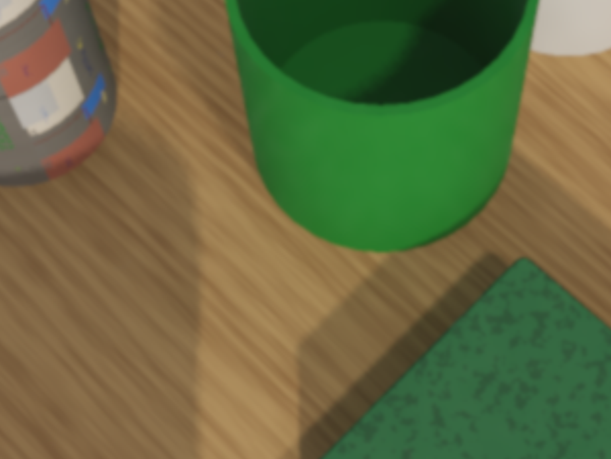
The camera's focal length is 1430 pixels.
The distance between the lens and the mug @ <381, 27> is 48.5 centimeters.
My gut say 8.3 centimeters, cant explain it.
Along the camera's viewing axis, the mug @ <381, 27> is 48.5 centimeters out.
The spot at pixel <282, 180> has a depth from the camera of 43.9 centimeters.
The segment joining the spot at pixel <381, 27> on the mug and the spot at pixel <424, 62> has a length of 2 centimeters.
